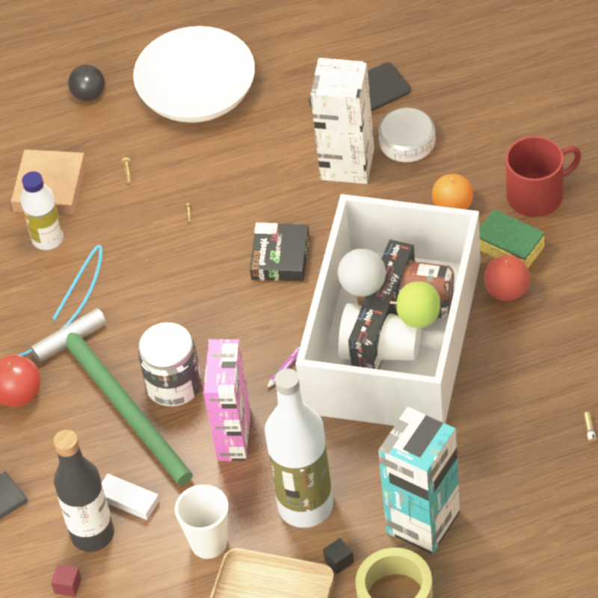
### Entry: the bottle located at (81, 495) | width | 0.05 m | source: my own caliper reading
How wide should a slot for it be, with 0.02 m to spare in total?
0.07 m

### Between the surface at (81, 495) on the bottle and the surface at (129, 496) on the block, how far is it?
0.12 m

